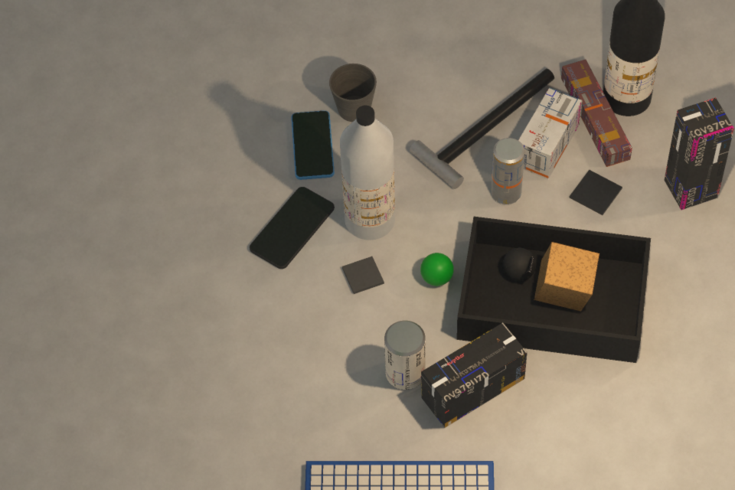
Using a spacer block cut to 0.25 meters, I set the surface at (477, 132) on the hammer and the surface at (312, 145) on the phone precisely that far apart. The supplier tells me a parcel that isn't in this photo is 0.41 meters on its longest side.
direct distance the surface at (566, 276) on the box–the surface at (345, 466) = 0.41 meters
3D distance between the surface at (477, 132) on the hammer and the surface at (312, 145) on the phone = 0.25 meters
